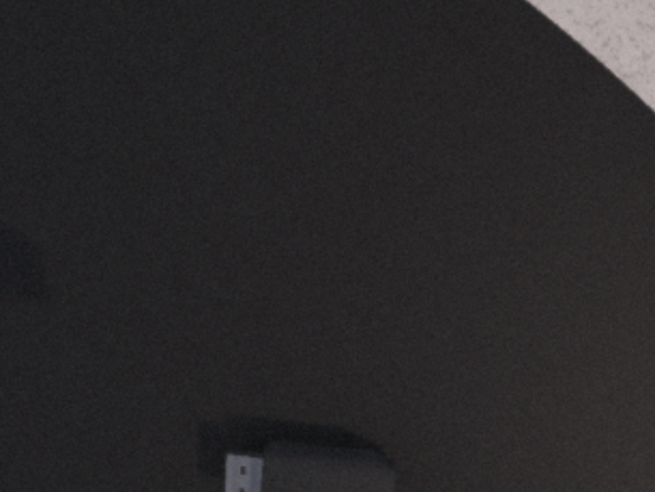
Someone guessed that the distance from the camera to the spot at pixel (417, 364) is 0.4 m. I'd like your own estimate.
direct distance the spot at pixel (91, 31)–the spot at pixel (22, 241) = 0.05 m.
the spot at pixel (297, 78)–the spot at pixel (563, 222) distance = 0.07 m.
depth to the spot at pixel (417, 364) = 0.15 m.
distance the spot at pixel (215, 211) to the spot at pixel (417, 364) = 0.06 m.
